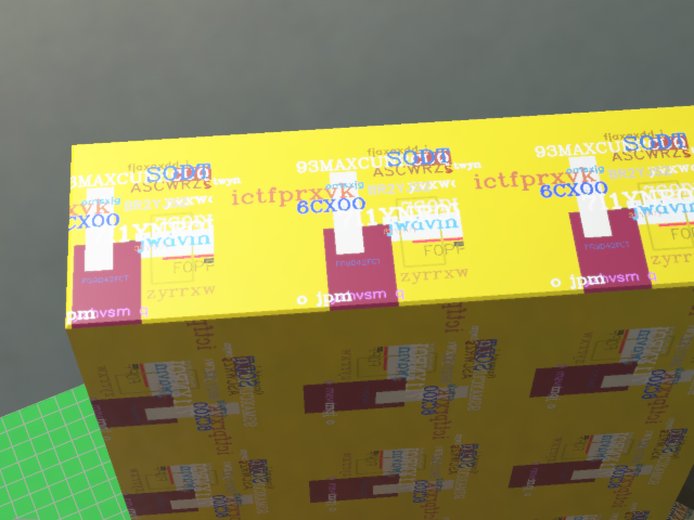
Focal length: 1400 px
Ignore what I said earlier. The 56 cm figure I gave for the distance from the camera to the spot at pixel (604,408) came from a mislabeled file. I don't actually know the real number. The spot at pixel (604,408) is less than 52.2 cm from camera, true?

Yes.

